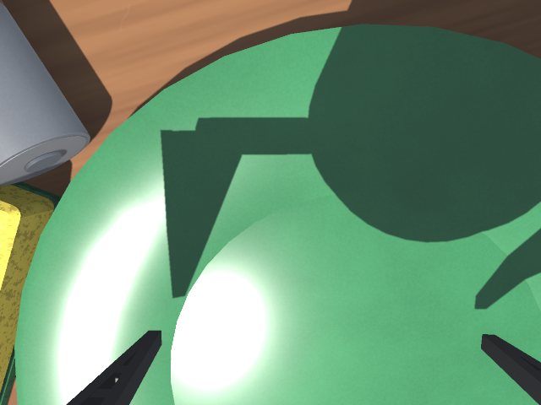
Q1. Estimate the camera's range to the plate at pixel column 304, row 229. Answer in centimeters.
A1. 13.1cm

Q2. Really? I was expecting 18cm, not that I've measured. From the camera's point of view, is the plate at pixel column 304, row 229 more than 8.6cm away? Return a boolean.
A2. True

